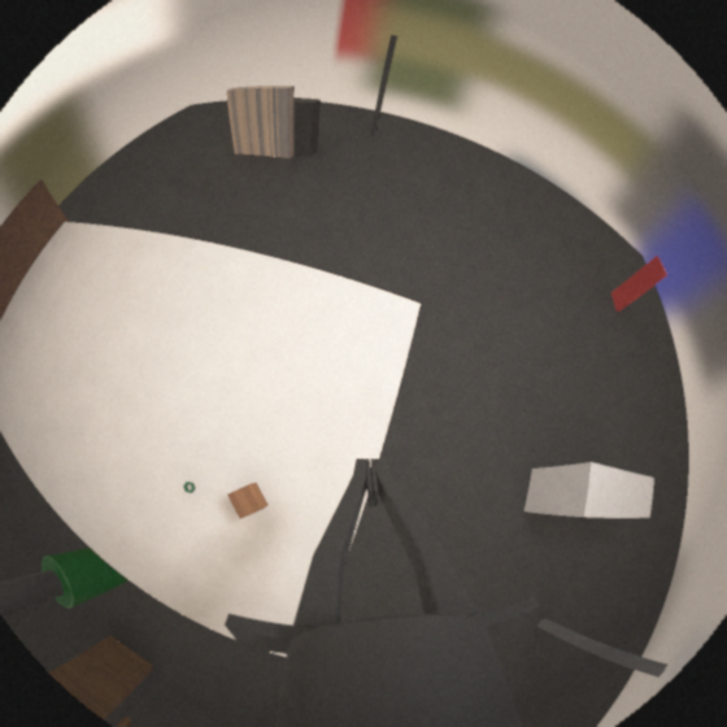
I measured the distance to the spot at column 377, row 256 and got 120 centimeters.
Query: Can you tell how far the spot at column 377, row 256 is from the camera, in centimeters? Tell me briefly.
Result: I'll go with the given 120 centimetres.
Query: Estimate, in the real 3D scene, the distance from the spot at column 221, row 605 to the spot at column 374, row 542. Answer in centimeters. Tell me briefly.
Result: It comes to 75 centimetres.
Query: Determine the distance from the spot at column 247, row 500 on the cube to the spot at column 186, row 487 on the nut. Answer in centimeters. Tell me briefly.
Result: 6.5 centimetres
